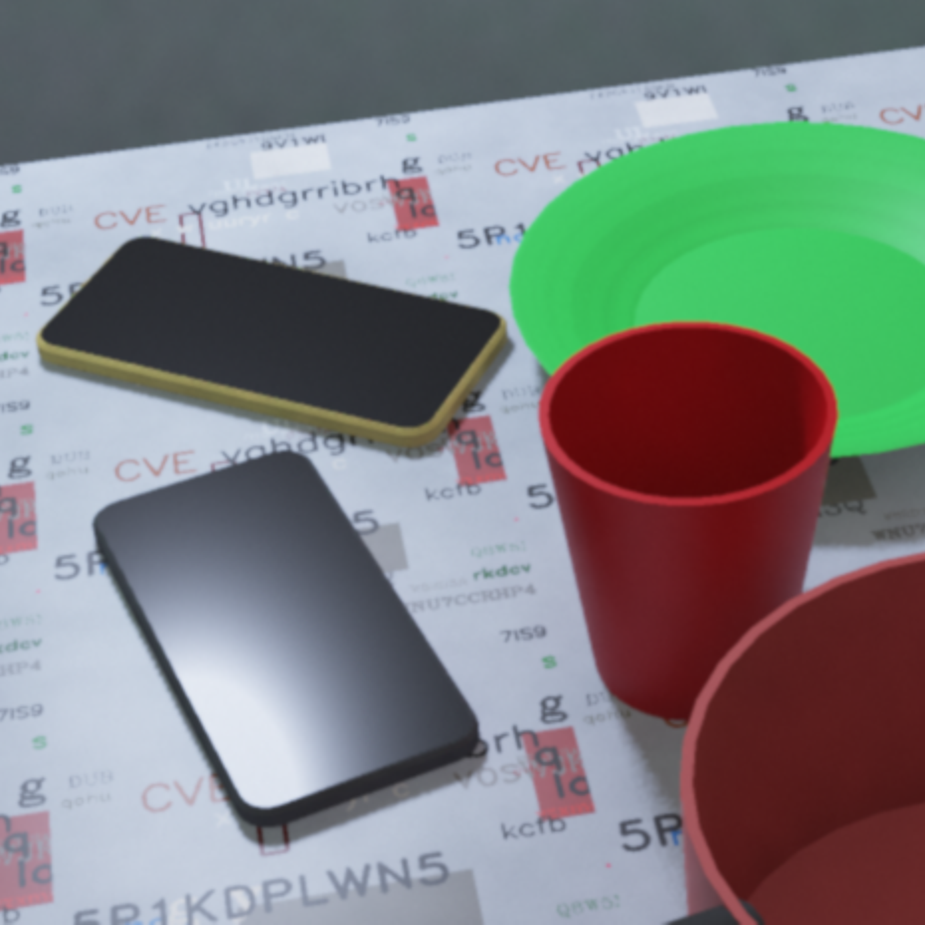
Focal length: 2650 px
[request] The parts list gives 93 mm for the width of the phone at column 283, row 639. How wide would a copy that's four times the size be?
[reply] That would be 372 mm.
